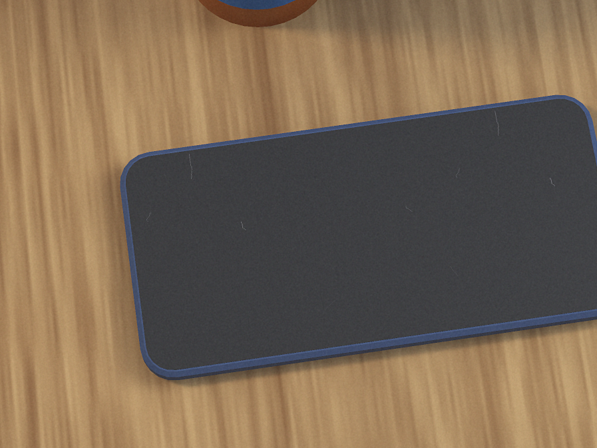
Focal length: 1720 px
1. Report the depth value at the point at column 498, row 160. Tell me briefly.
The point at column 498, row 160 sits about 552 mm away.
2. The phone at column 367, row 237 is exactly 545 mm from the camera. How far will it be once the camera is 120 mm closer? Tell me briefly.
That would be 425 mm.
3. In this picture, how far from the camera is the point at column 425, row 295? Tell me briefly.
540 mm.
